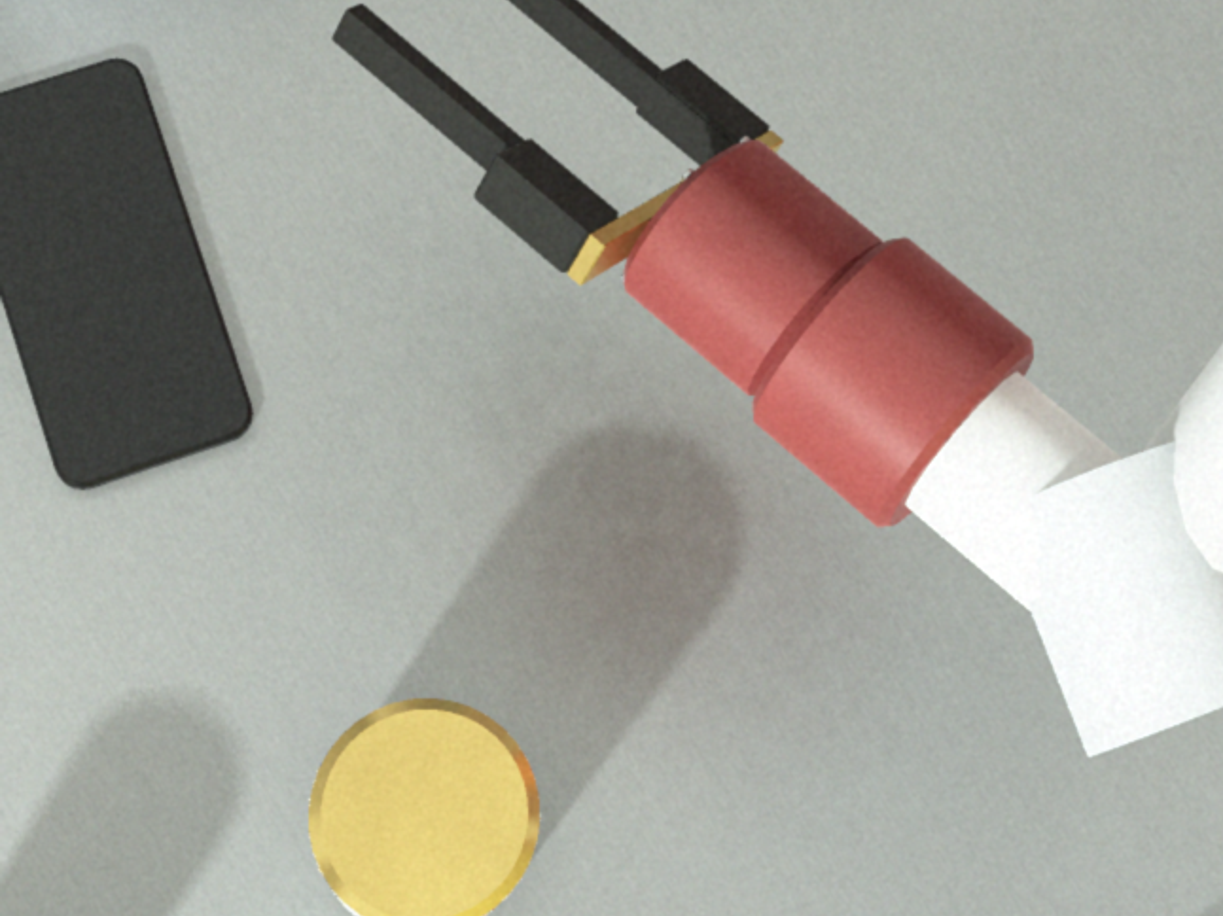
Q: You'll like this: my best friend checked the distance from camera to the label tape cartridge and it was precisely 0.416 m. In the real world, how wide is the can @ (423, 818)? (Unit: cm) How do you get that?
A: Depth ~ 94.2 cm
Edge pixels: (339, 899), (507, 732)
Size in pixels = sqrt((507 - 339)**2 + (899 - 732)**2) = 237 px
Focal length ~ 2950 px
True size = depth * size in pixels / focal length = 94.2 * 237 / 2950 = 7.6 cm
